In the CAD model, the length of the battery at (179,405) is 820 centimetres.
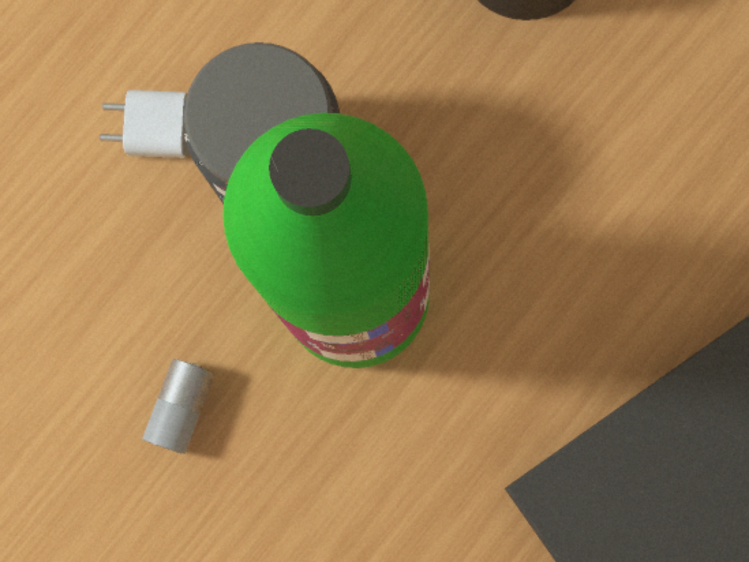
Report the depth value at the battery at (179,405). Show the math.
820 centimetres can't be right, so I'll go by the picture.
Actual size ≈ 5.0 cm
Opposite edges: (163, 446), (194, 363)
Size in pixels = √((194 − 163)² + (446 − 363)²) = 89 px
Focal length ≈ 1380 px
Depth = focal length × actual size / size in pixels = 1380 × 5.0 / 89 = 77.5 cm
